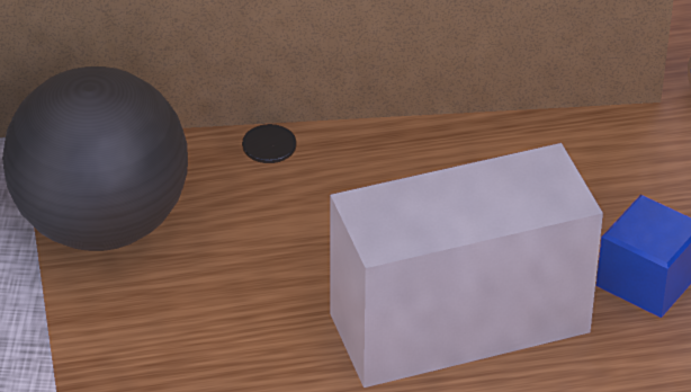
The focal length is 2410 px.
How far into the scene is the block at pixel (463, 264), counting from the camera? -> 31.9 inches
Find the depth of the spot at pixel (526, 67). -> 36.5 inches
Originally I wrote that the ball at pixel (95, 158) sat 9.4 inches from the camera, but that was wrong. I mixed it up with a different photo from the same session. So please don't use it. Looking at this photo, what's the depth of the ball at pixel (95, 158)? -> 33 inches
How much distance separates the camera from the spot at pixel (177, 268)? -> 34.6 inches
